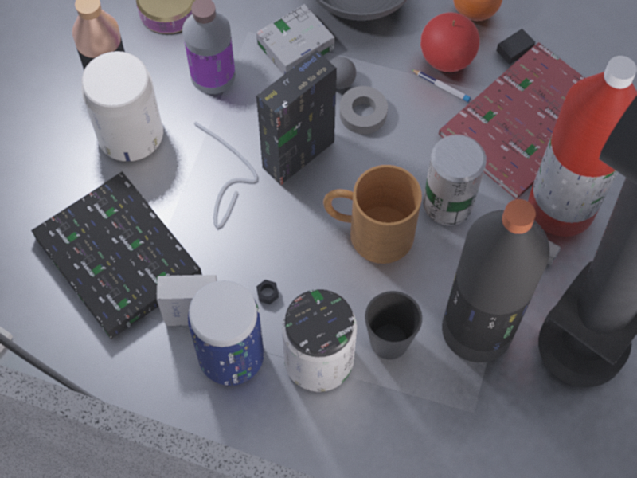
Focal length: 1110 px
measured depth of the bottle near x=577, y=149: 1.24 m
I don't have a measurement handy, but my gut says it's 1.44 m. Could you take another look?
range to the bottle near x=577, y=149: 1.24 m
